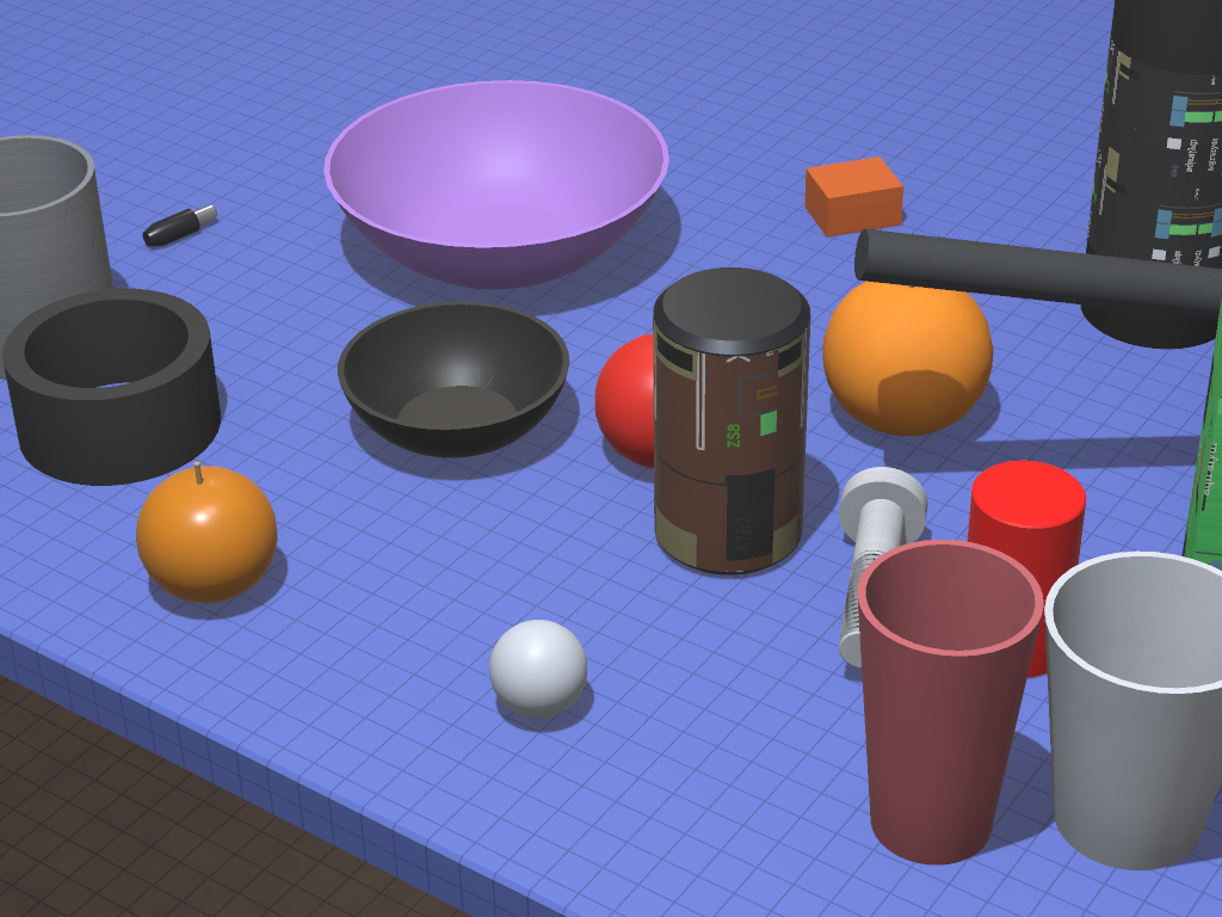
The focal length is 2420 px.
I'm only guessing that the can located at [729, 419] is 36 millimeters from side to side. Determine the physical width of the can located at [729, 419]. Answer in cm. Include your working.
Depth ≈ 102.7 cm
Opposite edges: (654, 421), (806, 421)
Size in pixels = 806 - 654 = 152 px
Real size = depth × size in pixels / focal length = 102.7 × 152 / 2420 = 6.5 cm
